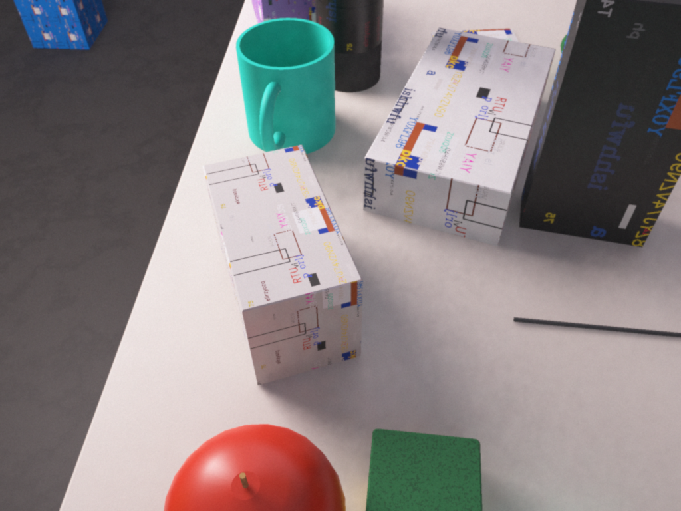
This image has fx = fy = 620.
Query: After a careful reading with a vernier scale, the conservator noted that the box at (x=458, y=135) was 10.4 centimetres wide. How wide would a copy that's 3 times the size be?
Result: 31.2 centimetres
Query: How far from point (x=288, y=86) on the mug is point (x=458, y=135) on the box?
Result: 13.3 centimetres
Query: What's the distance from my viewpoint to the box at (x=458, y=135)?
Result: 45.2 centimetres
